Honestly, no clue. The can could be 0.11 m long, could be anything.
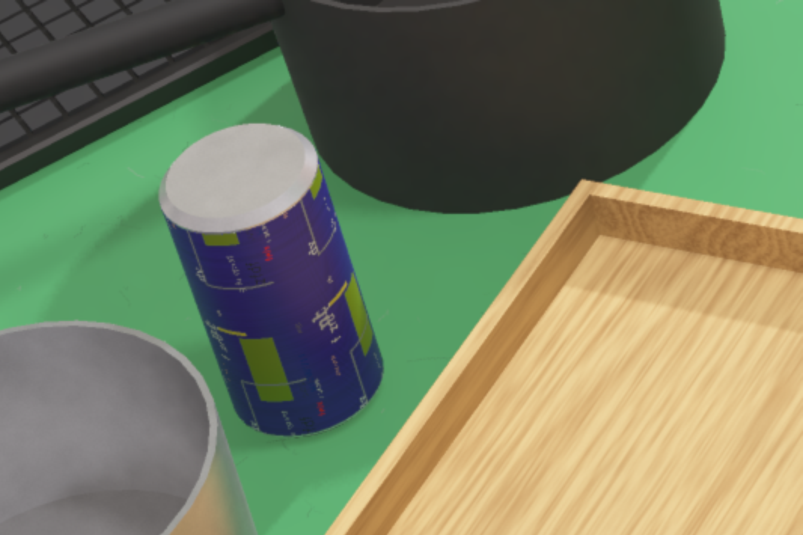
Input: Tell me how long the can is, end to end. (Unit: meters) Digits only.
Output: 0.13
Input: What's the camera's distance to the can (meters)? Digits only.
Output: 1.39
